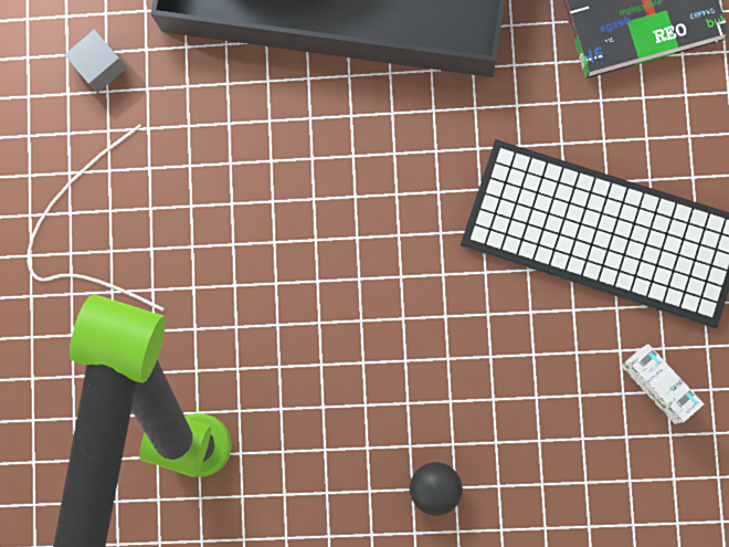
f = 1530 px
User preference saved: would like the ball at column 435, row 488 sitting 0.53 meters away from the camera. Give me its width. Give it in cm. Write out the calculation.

Distance ≈ 167.6 cm
Edge pixels: (410, 488), (462, 488)
Size in pixels = 462 - 410 = 52 px
Actual size = distance * size in pixels / focal length = 167.6 * 52 / 1530 = 5.7 cm
